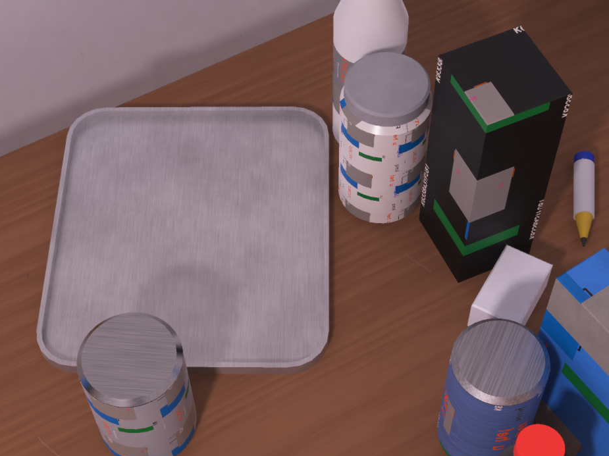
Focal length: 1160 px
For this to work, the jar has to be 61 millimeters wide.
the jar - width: 68 millimeters.
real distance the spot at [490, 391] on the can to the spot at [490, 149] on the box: 169 millimeters.
